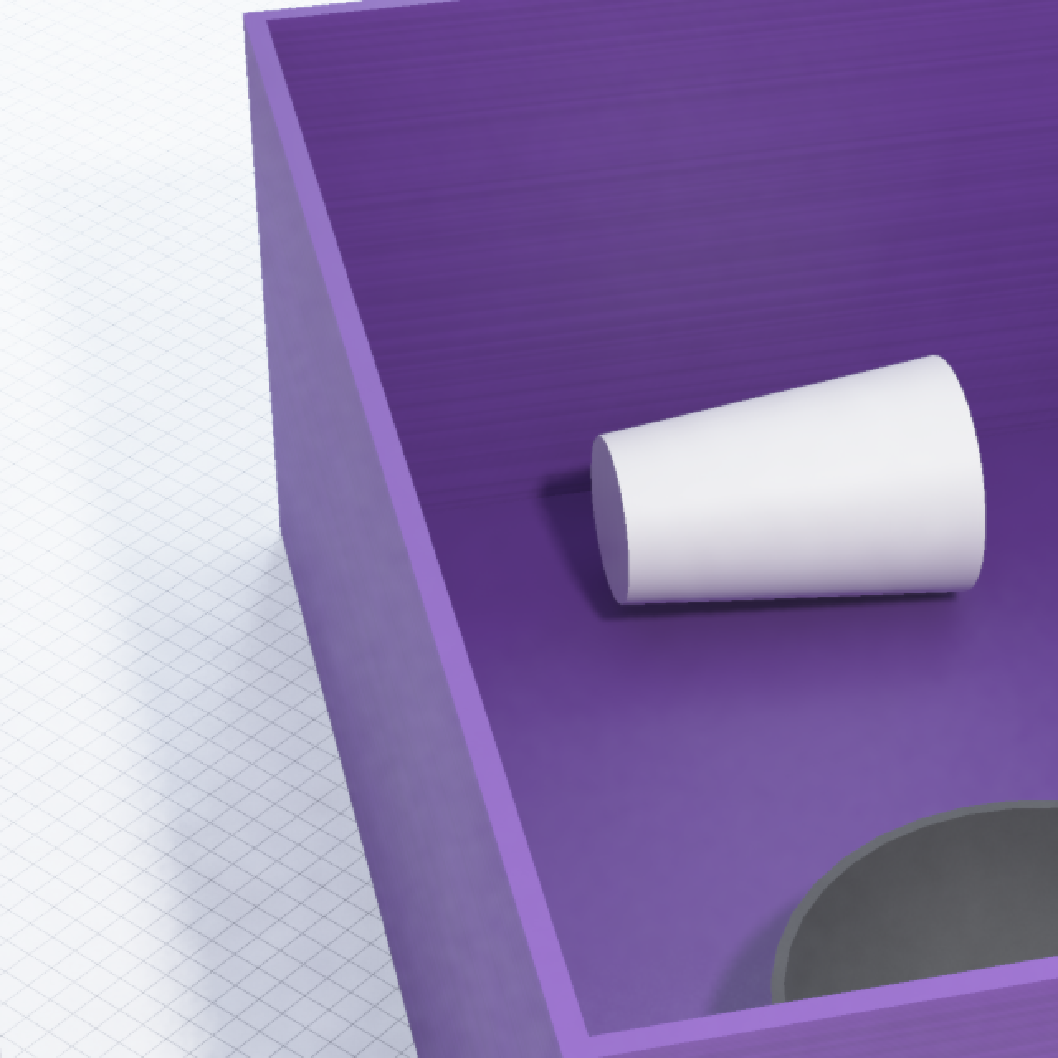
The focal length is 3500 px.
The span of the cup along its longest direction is 10.8 centimetres.
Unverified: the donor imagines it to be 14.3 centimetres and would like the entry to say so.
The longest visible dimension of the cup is 10.8 centimetres.
